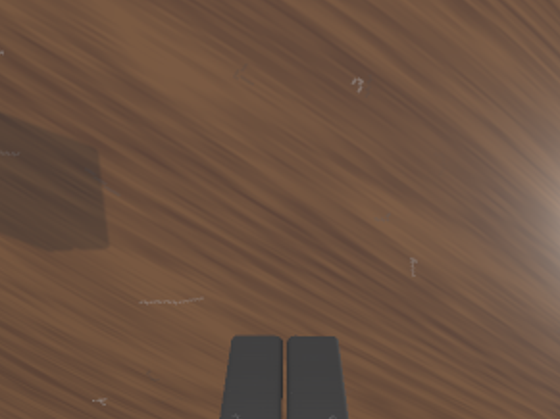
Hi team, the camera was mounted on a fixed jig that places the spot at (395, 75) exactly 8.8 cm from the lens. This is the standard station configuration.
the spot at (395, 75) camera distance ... 8.8 cm
